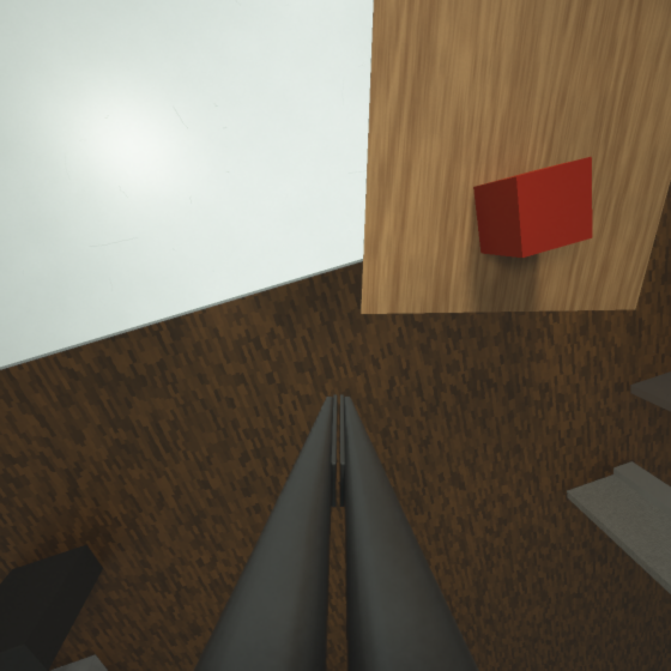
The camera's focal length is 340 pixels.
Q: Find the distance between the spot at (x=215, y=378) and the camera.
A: 102.4 centimetres
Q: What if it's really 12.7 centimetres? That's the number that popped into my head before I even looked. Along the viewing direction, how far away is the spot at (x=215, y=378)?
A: 102.4 centimetres
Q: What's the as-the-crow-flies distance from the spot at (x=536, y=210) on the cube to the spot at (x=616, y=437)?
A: 156 centimetres
